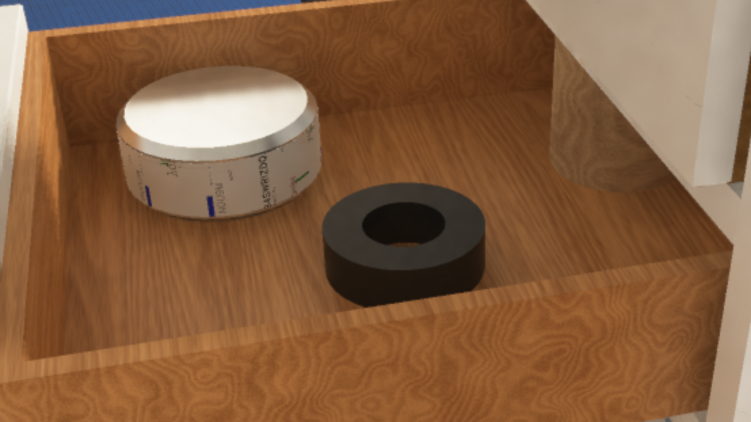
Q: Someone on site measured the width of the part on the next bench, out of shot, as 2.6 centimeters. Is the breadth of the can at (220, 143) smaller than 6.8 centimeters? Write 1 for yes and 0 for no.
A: 0
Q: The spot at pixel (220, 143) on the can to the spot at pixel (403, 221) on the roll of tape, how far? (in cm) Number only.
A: 8
